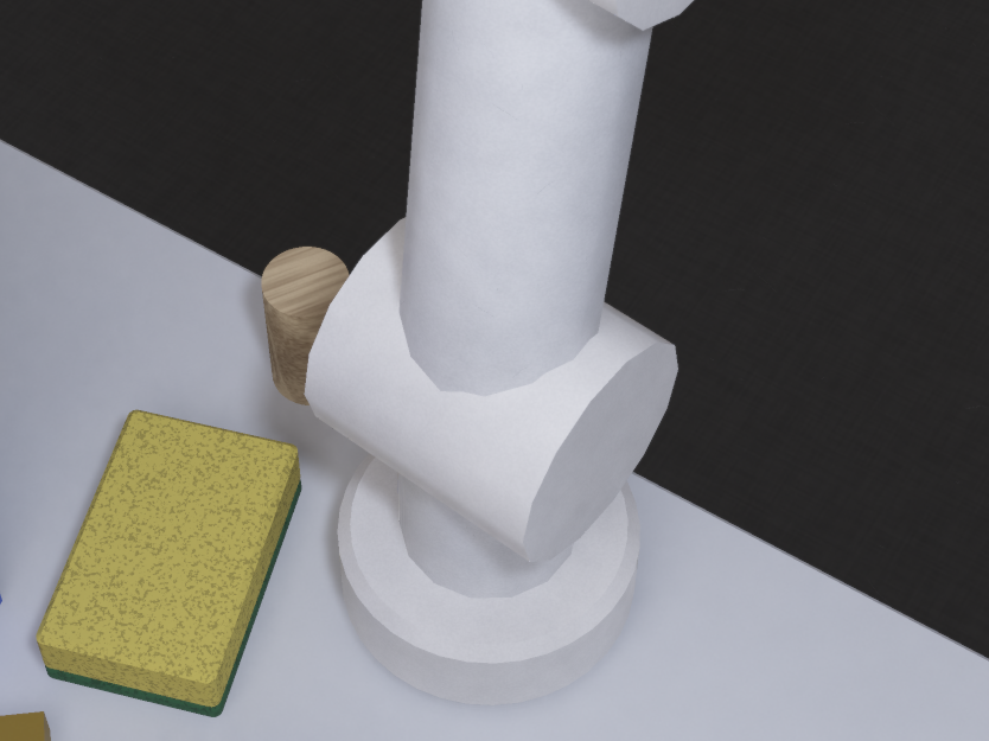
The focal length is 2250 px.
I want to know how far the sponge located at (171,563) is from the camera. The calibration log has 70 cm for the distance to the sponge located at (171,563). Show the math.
Depth: about 70.0 cm, as given
No estimate is needed, so the answer is 70.0 cm.
